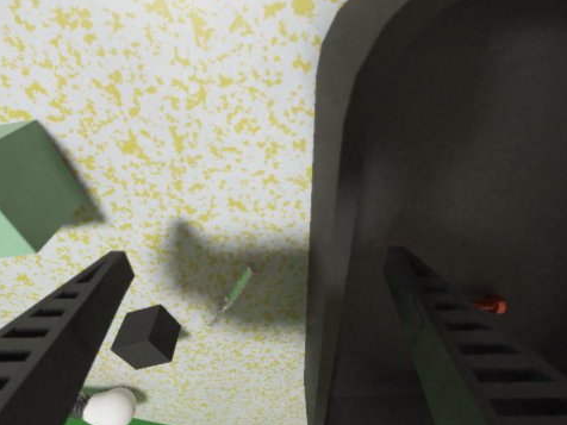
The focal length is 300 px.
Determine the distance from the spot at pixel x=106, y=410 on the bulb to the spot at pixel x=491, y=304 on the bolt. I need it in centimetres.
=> Approximately 27.6 cm.
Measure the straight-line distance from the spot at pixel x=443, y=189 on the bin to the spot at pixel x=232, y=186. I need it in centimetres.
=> Approximately 9.8 cm.
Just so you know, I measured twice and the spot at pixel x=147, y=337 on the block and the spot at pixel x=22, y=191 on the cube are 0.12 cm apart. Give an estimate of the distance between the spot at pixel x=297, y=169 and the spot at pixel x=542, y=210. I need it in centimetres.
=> Approximately 12.4 cm.
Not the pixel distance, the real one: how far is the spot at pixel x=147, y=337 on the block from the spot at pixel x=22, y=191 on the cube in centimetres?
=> That 0.12 cm doesn't fit this picture. I'd estimate 9.9 cm.
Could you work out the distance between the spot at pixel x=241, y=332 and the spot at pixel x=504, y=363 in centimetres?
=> Approximately 16.7 cm.
